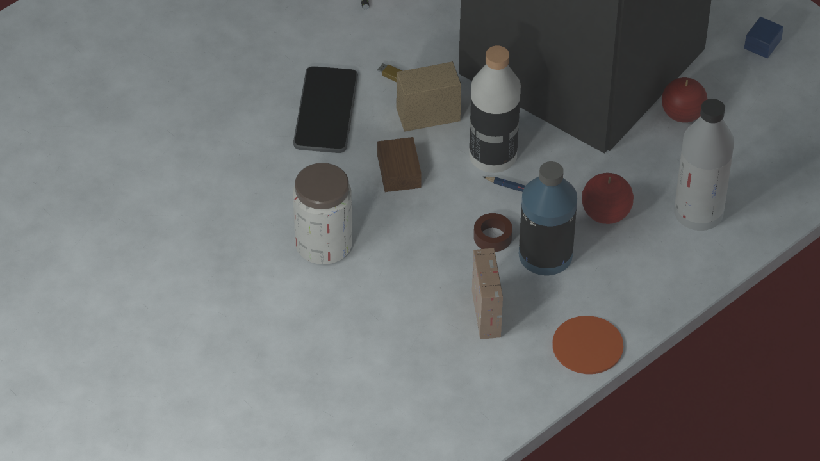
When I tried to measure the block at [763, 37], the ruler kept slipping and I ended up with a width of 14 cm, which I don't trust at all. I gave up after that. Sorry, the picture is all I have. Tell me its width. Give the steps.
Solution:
Depth: about 375.1 cm
Edge pixels: (748, 30), (778, 43)
Size in pixels = sqrt((778 - 748)^2 + (43 - 30)^2) = 33 px
Focal length: about 2730 px
Real size = depth * size in pixels / focal length = 375.1 * 33 / 2730 = 4.5 cm
